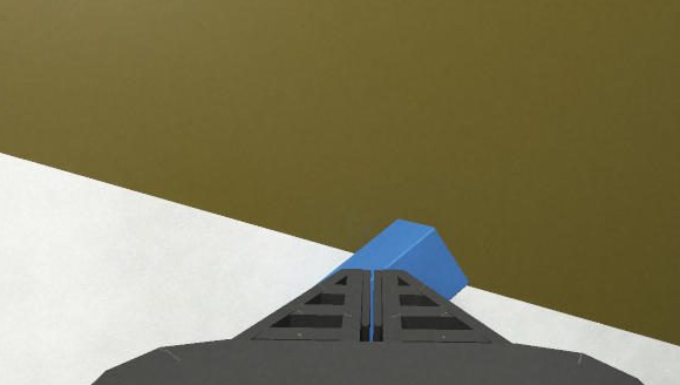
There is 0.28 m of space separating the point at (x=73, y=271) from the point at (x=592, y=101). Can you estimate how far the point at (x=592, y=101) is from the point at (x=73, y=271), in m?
0.28 m.
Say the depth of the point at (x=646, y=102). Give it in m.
0.331 m.
